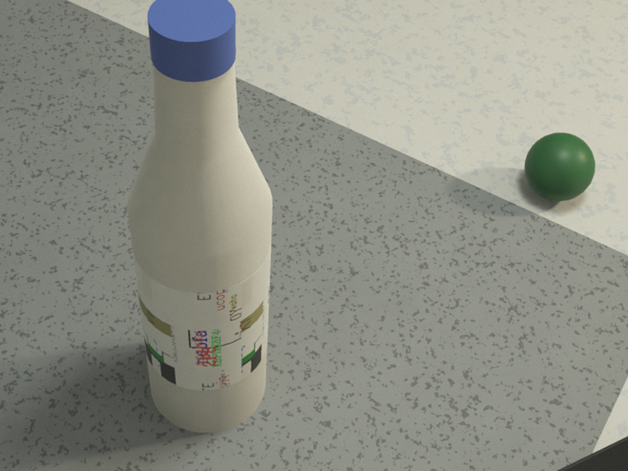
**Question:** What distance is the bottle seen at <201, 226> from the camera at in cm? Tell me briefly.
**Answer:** The range from the camera to the bottle seen at <201, 226> is 36.5 cm.

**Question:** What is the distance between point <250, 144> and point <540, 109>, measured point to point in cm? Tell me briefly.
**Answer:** The straight-line distance between point <250, 144> and point <540, 109> is 20.6 cm.

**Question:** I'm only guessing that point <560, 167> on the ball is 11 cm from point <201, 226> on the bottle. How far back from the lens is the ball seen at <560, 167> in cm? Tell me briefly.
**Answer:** The ball seen at <560, 167> has a depth from the camera of 56.9 cm.

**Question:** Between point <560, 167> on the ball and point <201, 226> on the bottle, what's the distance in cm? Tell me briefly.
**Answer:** Straight-line distance, point <560, 167> on the ball to point <201, 226> on the bottle: 28.2 cm.

